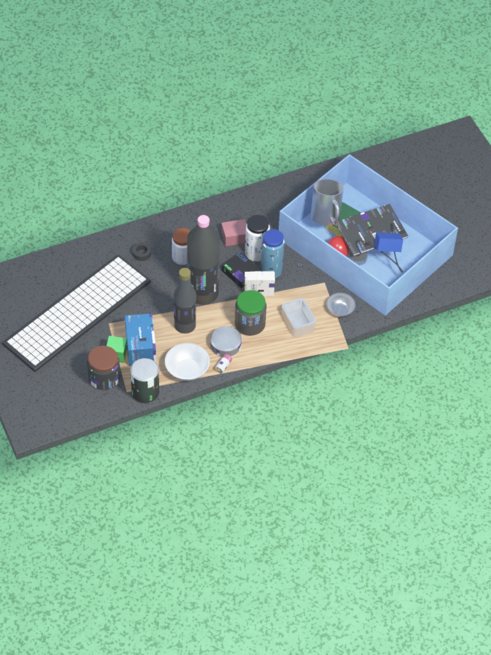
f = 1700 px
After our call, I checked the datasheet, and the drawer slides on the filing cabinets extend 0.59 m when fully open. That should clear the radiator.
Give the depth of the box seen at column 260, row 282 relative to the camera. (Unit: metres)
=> About 4.69 m
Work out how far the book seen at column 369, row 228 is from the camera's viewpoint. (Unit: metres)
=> About 4.77 m
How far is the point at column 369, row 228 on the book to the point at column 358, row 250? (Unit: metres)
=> About 0.08 m
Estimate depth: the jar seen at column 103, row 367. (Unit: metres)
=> About 4.47 m
